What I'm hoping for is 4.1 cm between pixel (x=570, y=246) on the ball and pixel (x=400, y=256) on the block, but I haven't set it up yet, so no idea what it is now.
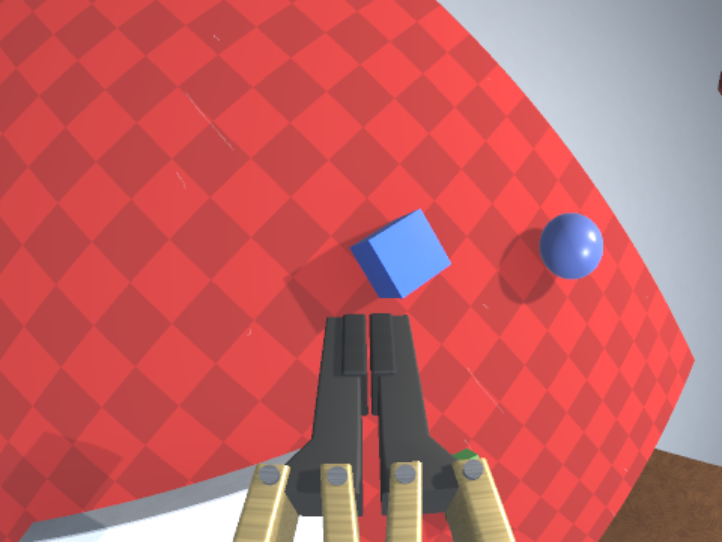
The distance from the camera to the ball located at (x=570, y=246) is 23 cm.
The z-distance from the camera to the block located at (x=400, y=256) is 19.9 cm.
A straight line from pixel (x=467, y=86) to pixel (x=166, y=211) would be 20.1 cm long.
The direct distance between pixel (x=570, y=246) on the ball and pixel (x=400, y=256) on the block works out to 11 cm.
